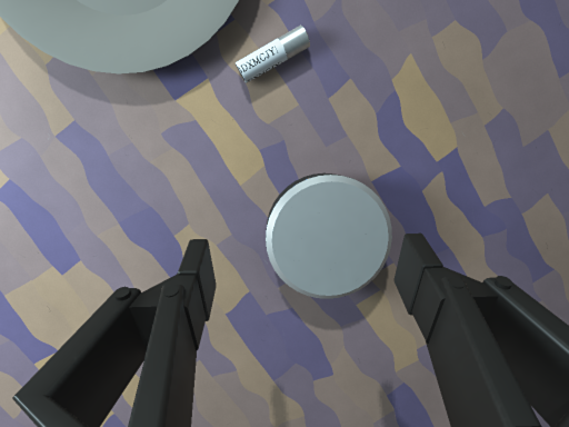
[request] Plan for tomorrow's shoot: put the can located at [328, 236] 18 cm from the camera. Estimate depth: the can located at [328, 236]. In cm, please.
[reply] 20.7 cm
